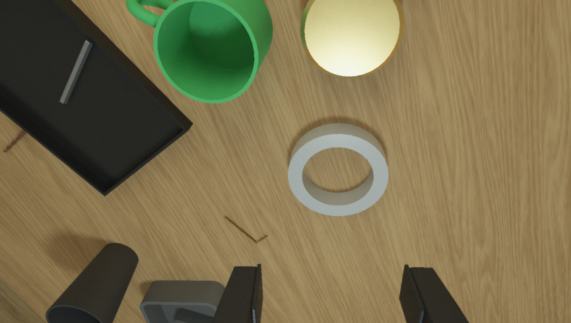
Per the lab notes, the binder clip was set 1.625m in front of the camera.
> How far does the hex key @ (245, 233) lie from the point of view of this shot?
About 0.493m.
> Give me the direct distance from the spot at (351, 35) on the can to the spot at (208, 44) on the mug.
Just about 0.138m.
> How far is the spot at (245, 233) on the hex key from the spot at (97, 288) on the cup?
About 0.191m apart.
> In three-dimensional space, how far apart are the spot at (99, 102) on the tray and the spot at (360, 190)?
Approximately 0.303m.
